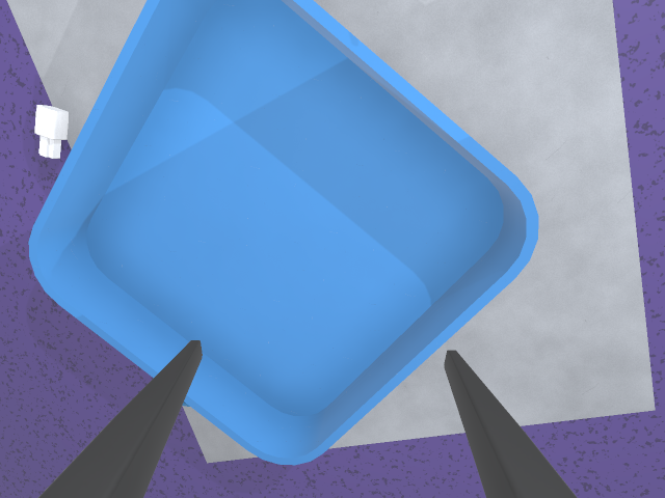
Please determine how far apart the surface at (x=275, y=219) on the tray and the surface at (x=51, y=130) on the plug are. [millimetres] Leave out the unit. 176
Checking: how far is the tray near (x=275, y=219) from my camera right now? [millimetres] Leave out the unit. 276
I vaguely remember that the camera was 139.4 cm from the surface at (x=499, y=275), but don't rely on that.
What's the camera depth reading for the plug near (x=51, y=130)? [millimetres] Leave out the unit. 273
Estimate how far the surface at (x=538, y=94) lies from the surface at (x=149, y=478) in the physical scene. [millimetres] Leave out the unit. 271
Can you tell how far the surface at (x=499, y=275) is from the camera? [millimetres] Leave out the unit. 220
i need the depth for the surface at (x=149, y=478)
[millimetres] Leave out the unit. 105
